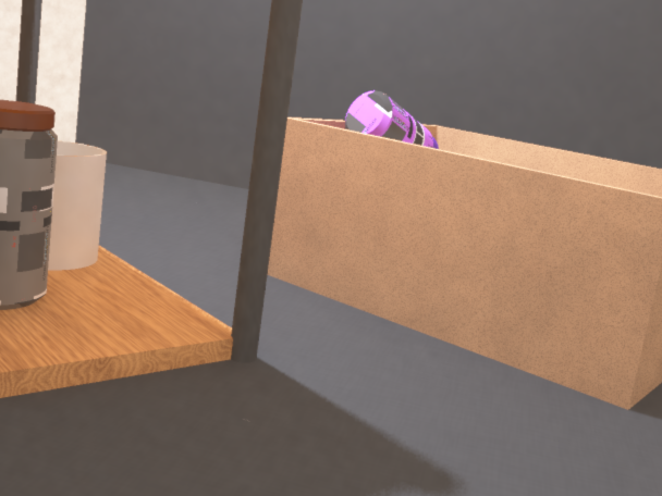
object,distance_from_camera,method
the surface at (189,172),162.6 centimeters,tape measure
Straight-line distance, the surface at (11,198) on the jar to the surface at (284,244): 33.1 centimeters.
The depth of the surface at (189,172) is 162.6 centimeters.
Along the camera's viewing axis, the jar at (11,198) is 60.5 centimeters out.
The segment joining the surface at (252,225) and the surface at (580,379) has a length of 31.2 centimeters.
